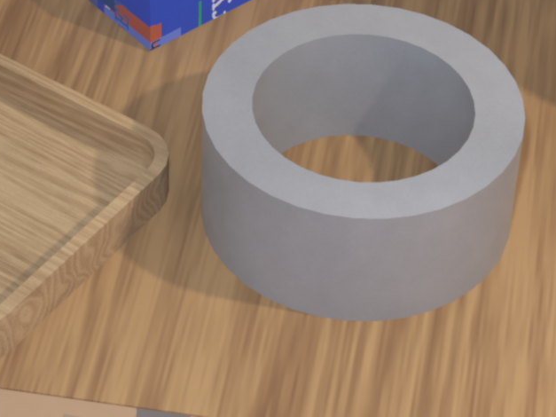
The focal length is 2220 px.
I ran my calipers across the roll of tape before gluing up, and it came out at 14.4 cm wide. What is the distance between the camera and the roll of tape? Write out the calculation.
Real size ~ 14.4 cm, as given
Edge pixels: (201, 159), (518, 165)
Apparent size = sqrt((518 - 201)**2 + (165 - 159)**2) = 317 px
Distance from the camera = focal length * real size / apparent size = 2220 * 14.4 / 317 = 100.8 cm
